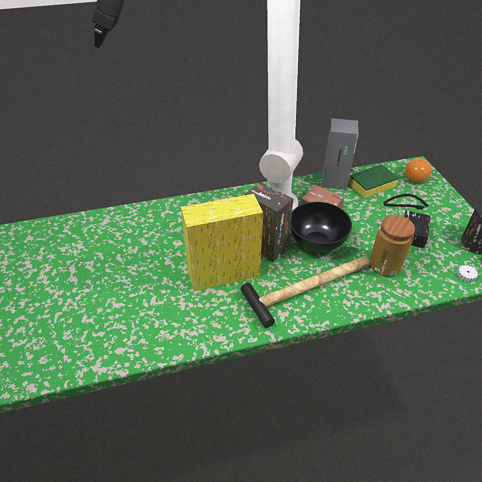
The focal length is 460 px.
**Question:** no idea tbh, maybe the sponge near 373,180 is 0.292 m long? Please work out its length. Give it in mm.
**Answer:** 121 millimetres.

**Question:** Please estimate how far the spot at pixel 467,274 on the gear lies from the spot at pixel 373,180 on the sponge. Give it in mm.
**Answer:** 361 millimetres.

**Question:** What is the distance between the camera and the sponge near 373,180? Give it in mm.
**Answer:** 1291 millimetres.

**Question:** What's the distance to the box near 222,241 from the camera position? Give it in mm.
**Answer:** 966 millimetres.

